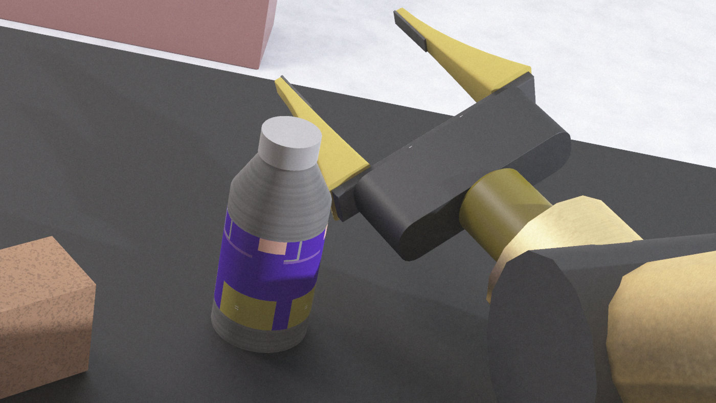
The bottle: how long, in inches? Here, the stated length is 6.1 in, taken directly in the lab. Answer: 6.1
